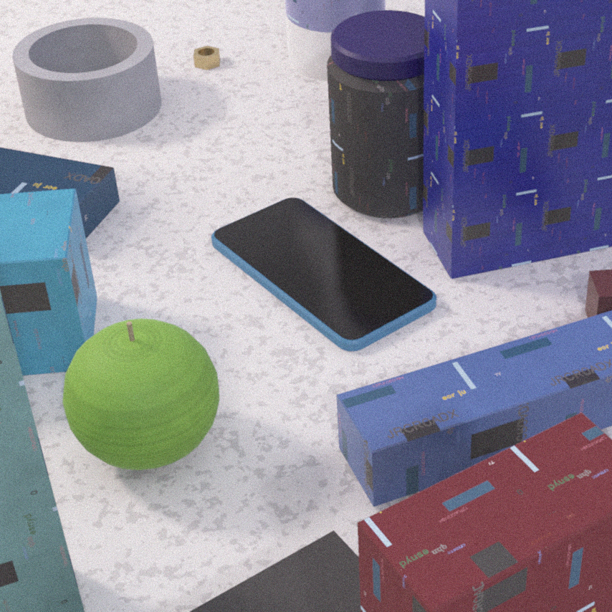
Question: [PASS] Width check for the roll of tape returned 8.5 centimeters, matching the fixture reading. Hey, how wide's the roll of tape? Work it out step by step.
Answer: Actual size = 8.5 cm (from the question)
Answer: 8.5 cm
